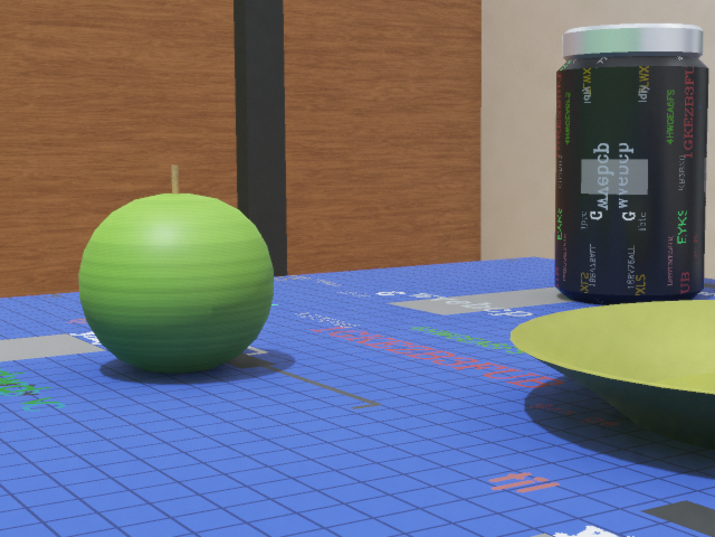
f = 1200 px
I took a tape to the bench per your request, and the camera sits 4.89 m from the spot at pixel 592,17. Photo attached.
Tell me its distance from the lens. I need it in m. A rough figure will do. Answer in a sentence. The spot at pixel 592,17 sits 4.89 m from the camera.
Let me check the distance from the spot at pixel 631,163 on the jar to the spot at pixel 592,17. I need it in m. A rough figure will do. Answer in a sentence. In the real scene, the spot at pixel 631,163 on the jar and the spot at pixel 592,17 are separated by 4.43 m, point to point.
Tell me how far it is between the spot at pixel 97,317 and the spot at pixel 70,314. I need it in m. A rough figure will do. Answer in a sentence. Taking depth into account, the spot at pixel 97,317 and the spot at pixel 70,314 are 0.19 m apart.
